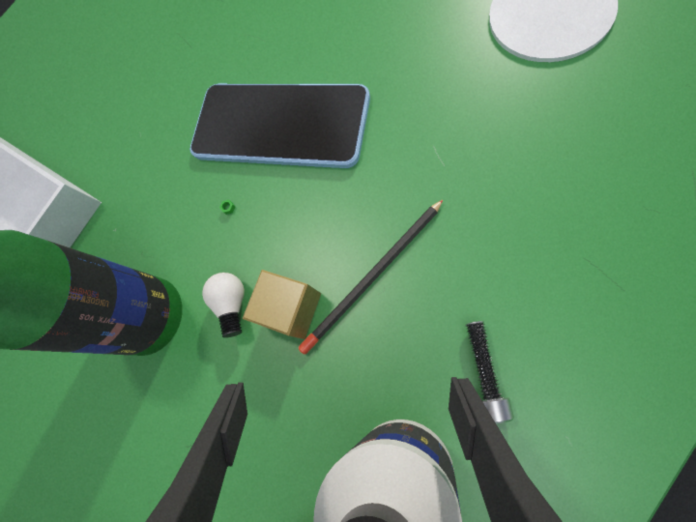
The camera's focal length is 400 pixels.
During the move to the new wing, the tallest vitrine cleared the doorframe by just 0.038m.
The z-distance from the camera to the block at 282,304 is 0.247m.
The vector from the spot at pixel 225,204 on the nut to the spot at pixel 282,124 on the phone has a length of 0.077m.
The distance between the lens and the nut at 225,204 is 0.312m.
